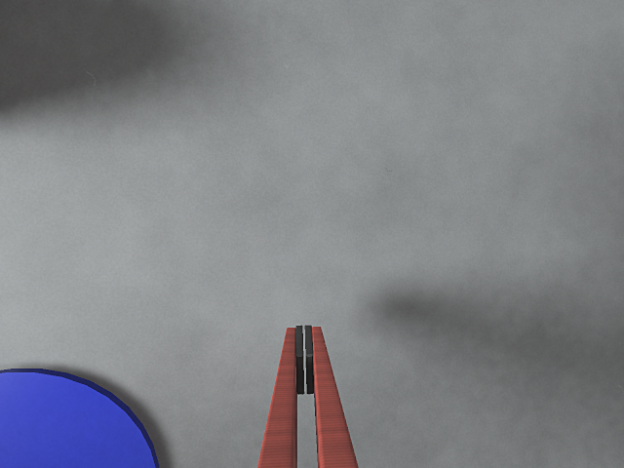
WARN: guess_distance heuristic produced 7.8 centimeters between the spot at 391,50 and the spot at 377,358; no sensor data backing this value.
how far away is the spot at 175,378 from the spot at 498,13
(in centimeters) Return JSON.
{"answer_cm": 22.5}
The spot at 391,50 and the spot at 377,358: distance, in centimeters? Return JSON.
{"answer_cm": 14.1}
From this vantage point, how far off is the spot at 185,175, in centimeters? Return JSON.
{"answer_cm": 13.8}
